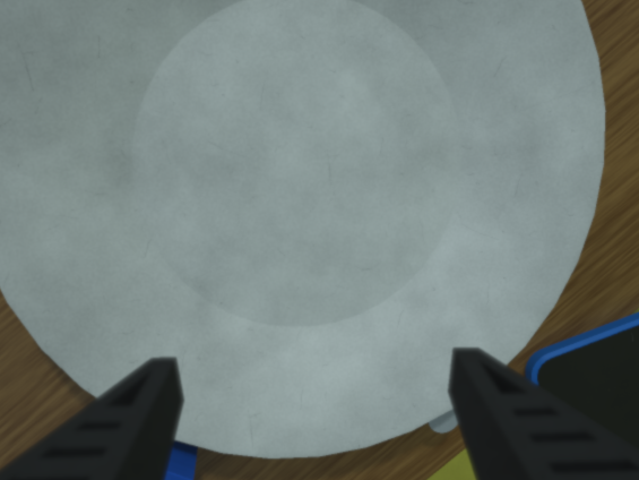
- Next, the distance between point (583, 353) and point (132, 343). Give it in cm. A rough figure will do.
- It's about 20 cm.
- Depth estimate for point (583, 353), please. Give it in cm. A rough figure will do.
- The camera is 23 cm from point (583, 353).
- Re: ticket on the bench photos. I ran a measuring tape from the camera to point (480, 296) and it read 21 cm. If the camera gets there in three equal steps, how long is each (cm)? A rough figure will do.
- It works out to 7 cm.
